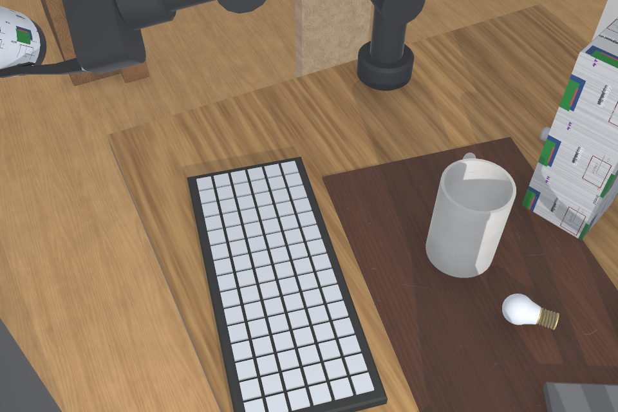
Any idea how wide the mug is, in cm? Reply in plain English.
6.6 cm or so.

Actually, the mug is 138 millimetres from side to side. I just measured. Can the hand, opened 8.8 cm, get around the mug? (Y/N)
N

